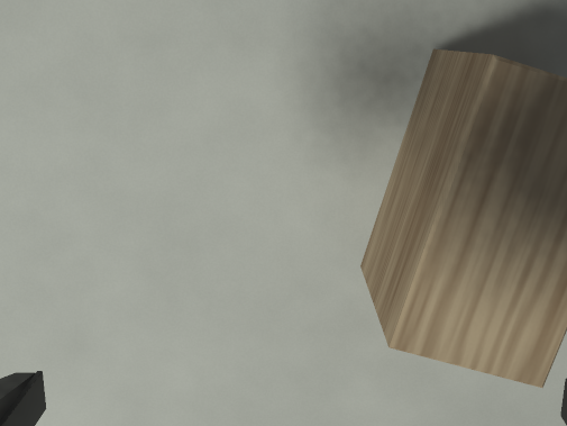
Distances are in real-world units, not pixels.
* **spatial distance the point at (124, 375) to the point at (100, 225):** 6 cm.
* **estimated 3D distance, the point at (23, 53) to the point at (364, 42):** 13 cm.
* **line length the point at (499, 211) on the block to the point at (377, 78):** 9 cm.
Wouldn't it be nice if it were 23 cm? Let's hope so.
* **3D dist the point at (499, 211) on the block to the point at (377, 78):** 9 cm.
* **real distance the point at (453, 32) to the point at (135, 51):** 12 cm.
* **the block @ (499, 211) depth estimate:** 19 cm.
